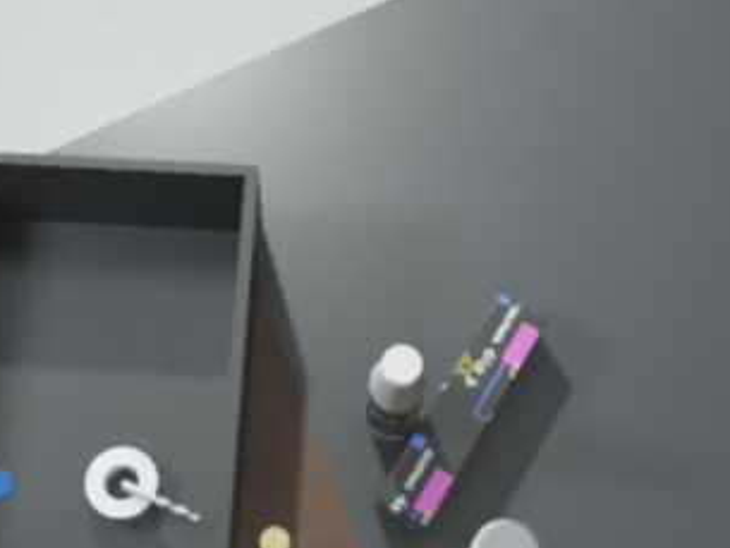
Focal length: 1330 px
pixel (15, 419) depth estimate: 114.2 cm
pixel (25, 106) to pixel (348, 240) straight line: 115.7 cm
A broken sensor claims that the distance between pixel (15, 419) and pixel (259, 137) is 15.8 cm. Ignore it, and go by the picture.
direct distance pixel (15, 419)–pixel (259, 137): 34.9 cm
